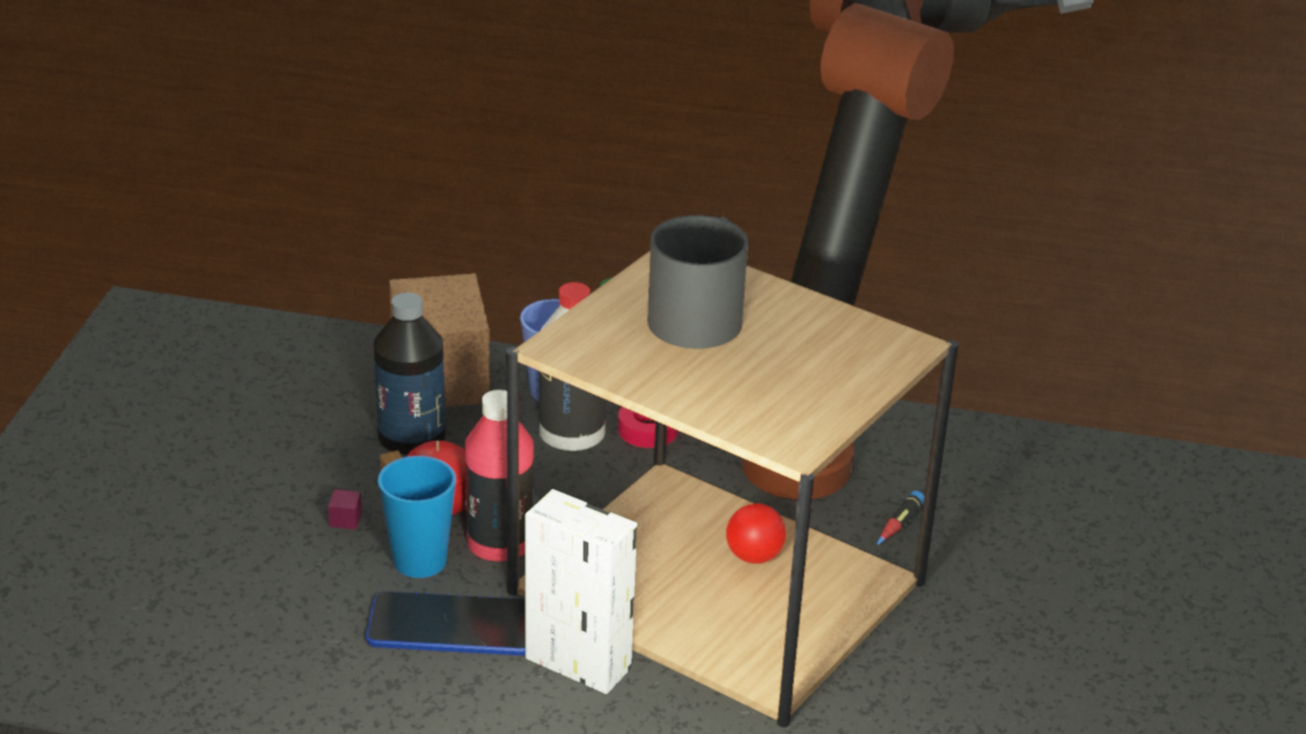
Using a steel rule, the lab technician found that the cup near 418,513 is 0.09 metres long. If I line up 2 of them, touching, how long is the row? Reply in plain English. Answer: That comes to 0.18 metres.
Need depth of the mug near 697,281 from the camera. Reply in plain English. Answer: 1.53 metres.
